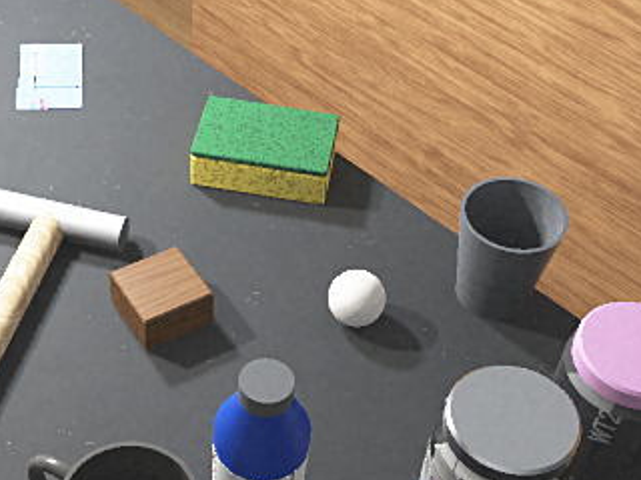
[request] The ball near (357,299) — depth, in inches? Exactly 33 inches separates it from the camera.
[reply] That's given as 33 inches.
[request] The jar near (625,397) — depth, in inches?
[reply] 27.4 inches from the camera.
